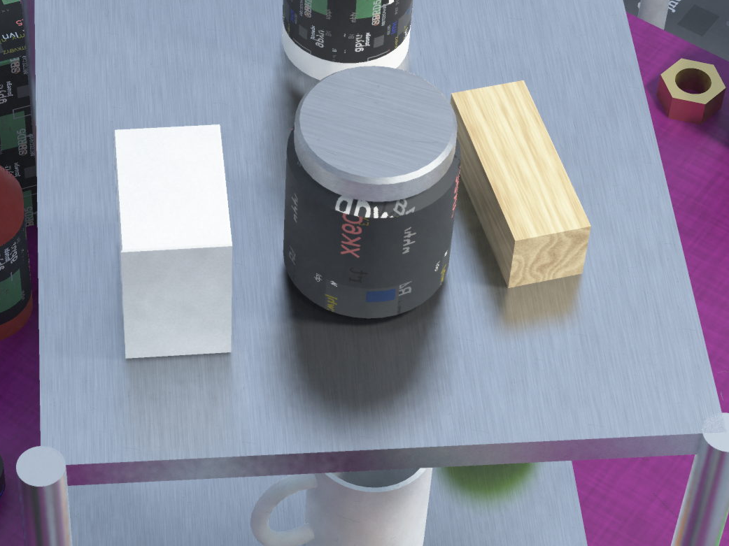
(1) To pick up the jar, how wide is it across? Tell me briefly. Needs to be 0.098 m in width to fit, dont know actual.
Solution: That'd be about 0.074 m.
